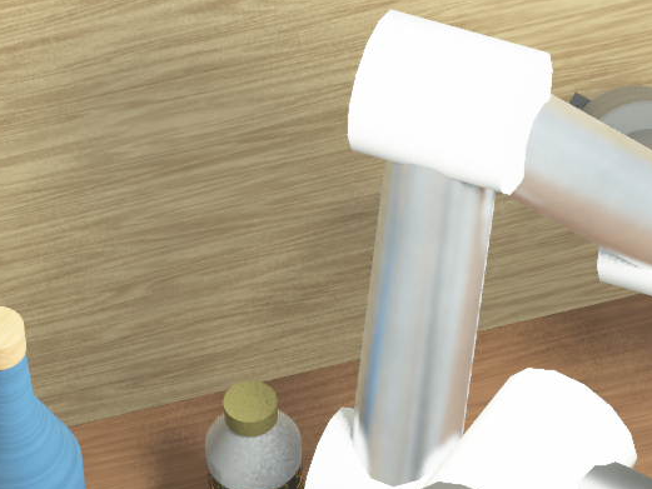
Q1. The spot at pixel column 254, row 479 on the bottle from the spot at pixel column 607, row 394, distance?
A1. Roughly 0.25 m.

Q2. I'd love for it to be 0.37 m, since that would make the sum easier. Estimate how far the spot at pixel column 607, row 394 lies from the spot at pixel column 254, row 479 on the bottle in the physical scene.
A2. 0.25 m

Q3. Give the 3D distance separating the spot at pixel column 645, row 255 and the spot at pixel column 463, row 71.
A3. About 0.2 m, straight-line.

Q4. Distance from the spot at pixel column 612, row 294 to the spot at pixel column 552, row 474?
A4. Looks like 1 m.

